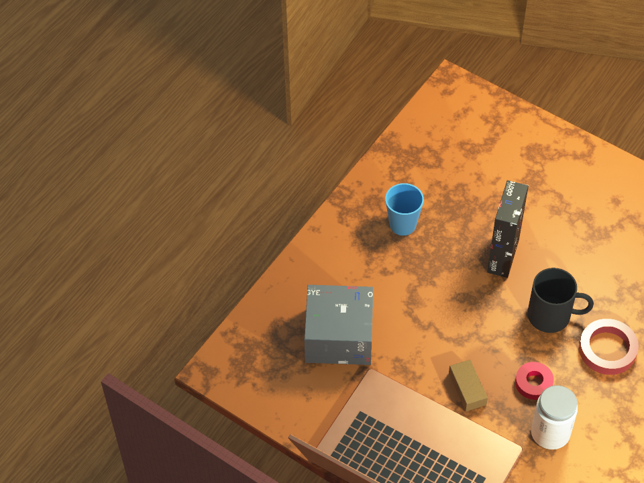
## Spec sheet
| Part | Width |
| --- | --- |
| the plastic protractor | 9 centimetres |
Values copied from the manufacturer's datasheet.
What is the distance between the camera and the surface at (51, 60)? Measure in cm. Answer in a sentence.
The surface at (51, 60) sits about 428 centimetres away.
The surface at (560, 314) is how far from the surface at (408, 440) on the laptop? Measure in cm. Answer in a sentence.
They're about 38 centimetres apart.
